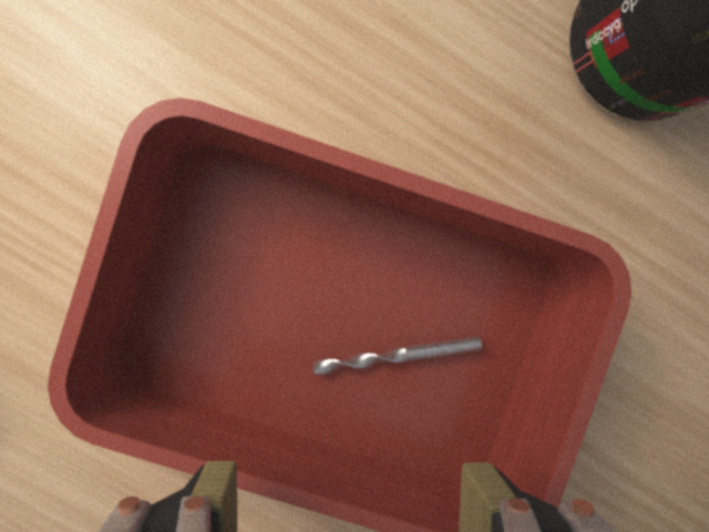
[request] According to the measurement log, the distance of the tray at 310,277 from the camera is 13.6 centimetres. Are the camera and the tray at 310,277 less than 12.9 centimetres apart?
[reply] No
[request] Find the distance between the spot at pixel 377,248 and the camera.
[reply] Around 13.8 centimetres
